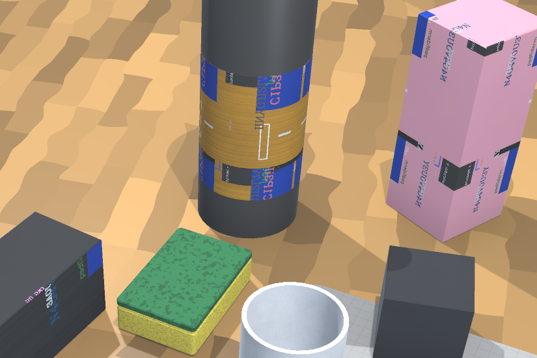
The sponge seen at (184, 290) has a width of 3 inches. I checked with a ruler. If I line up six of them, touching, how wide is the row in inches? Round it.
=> 18
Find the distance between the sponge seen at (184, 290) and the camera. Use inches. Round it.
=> 31
